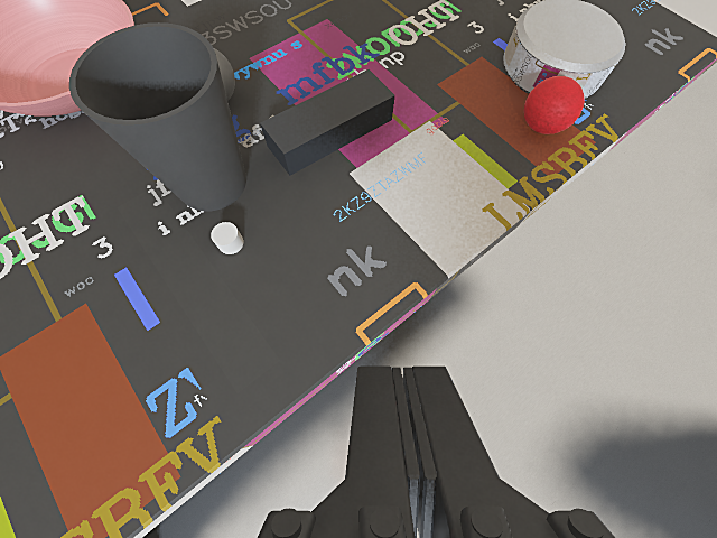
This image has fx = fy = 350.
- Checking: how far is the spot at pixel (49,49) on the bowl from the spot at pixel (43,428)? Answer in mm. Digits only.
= 307
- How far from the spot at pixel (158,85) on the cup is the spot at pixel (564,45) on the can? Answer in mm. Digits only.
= 290
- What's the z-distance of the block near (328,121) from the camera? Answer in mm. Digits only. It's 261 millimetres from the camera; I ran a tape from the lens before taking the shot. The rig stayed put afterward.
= 261
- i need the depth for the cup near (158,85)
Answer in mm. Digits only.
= 220
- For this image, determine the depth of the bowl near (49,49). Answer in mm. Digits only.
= 311
